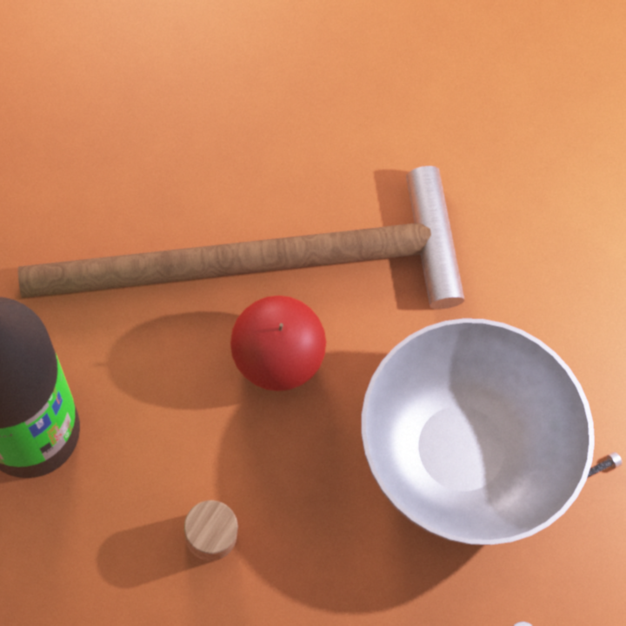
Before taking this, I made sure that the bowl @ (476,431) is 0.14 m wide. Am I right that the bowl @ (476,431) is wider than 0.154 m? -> No
